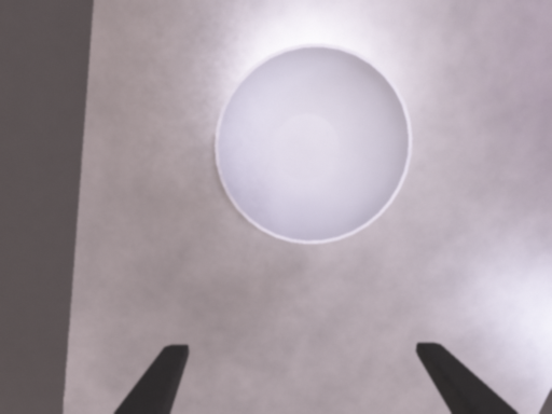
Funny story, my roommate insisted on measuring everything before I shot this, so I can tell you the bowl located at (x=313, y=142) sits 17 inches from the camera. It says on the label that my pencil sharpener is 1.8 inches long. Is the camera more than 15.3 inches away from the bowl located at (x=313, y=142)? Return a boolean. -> True
